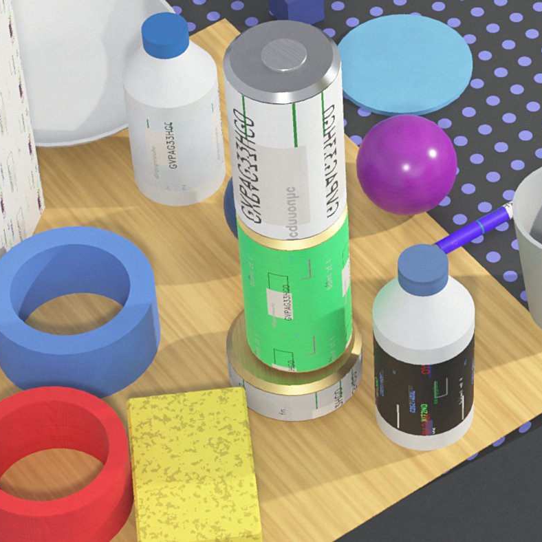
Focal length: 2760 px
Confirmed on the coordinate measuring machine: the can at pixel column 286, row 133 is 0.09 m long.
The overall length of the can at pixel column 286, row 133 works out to 0.09 m.
